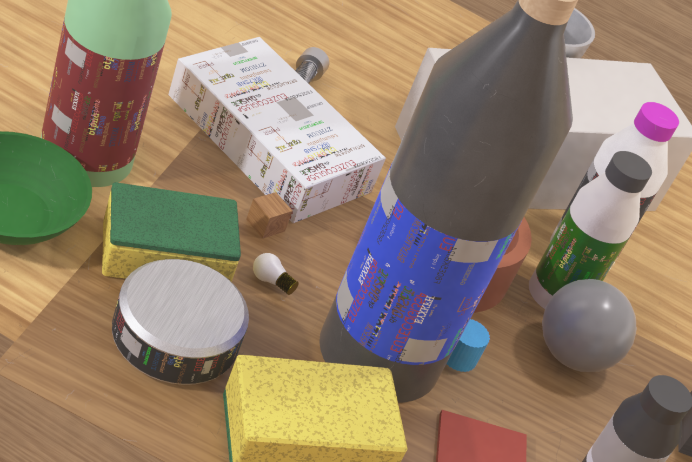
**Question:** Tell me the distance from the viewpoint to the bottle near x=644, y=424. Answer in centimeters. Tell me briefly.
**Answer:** Somewhere near 87.2 centimetres.

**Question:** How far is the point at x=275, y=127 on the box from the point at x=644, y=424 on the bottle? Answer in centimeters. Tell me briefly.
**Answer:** Estimated: 35.7 centimetres.

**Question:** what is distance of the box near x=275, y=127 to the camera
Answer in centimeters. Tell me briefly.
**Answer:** About 104.1 centimetres from the camera.

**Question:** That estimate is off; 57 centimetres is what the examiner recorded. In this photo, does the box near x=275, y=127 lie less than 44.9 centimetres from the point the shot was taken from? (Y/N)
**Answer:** N.

